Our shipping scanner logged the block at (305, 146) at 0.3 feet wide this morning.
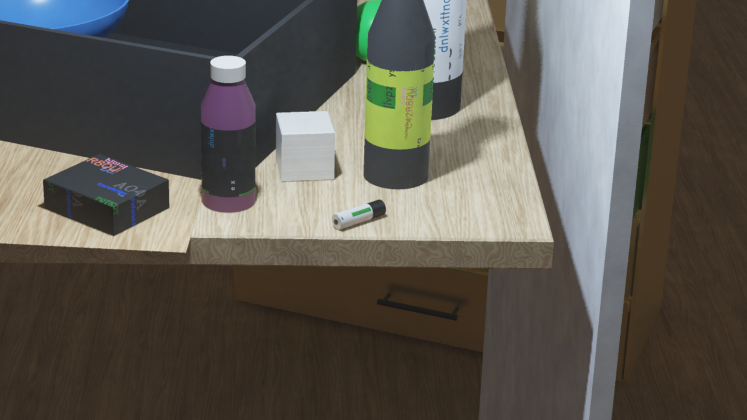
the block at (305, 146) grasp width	0.3 feet
